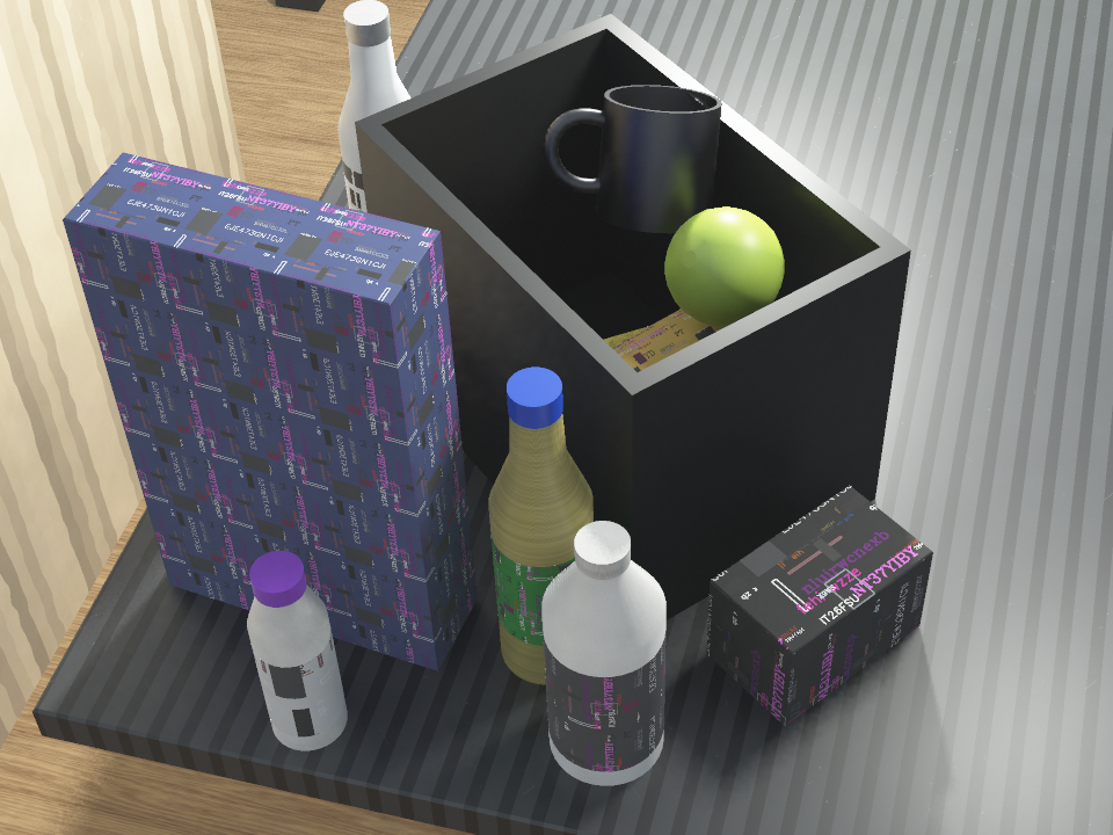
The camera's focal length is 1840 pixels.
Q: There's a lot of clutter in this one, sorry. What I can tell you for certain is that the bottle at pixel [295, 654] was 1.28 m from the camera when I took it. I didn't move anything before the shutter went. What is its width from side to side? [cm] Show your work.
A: Distance from the camera = 128.0 cm (your figure)
Opposite edges: (255, 659), (332, 641)
Apparent size = √((332 − 255)² + (659 − 641)²) = 79 px
True size = distance from the camera × apparent size / focal length = 128.0 × 79 / 1840 = 5.5 cm
